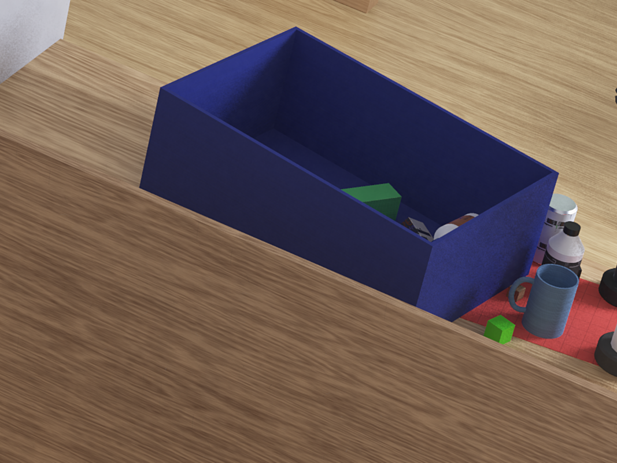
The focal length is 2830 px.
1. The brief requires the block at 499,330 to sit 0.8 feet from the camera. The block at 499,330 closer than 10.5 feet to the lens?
No.
